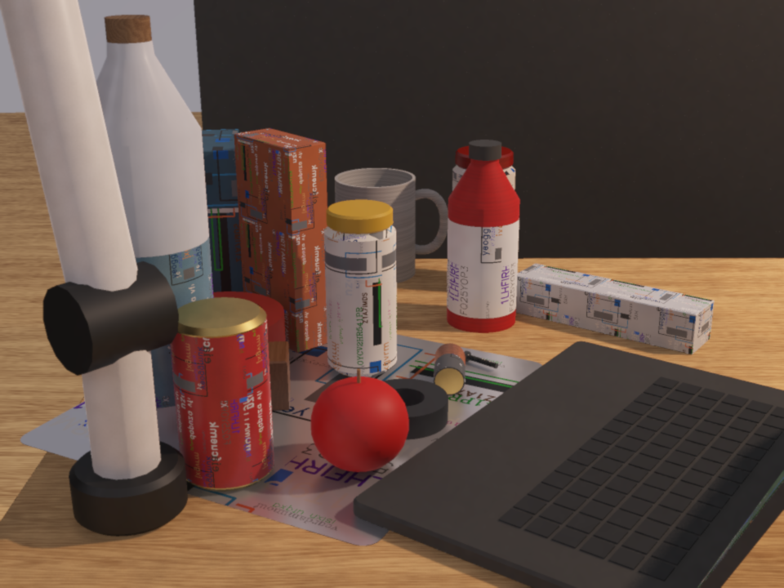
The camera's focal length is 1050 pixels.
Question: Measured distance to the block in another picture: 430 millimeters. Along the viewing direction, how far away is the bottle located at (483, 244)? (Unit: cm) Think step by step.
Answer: Actual span: about 6.5 cm
Edge pixels: (447, 235), (517, 236)
Span in pixels = sqrt((517 - 447)^2 + (236 - 235)^2) = 70 px
Distance from the camera = focal length * actual span / span in pixels = 1050 * 6.5 / 70 = 97.5 cm
